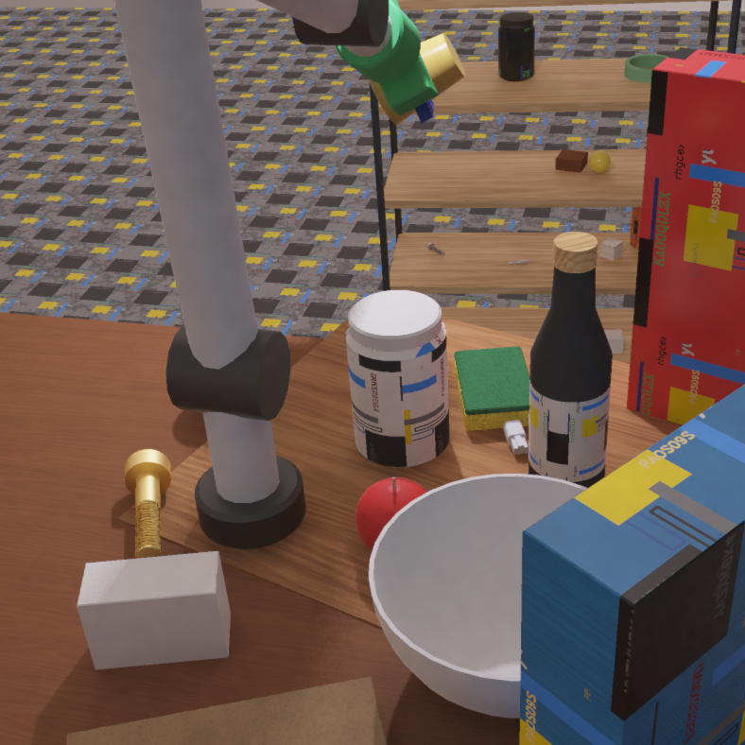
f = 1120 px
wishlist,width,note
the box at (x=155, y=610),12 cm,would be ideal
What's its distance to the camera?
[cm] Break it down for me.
Real span ≈ 10.0 cm
Opposite edges: (80, 617), (228, 603)
Apparent span = √((228 - 80)² + (617 - 603)²) = 149 px
Distance from the camera = focal length · real span / apparent span = 1120 · 10.0 / 149 = 75.2 cm
